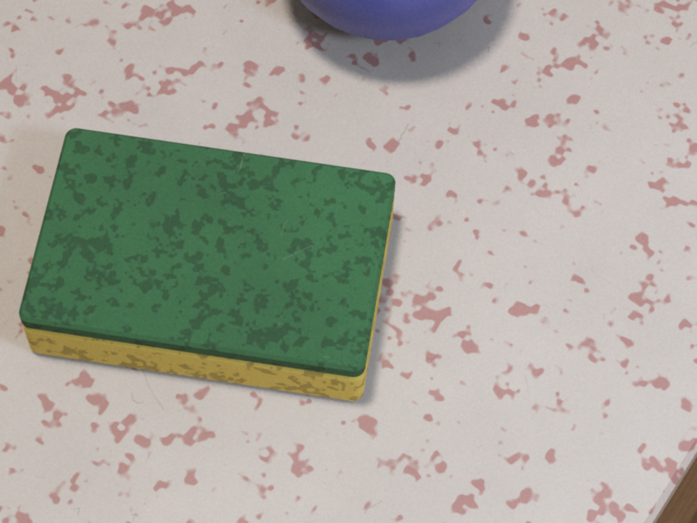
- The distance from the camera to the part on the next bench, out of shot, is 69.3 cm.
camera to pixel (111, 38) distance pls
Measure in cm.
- 58.3 cm
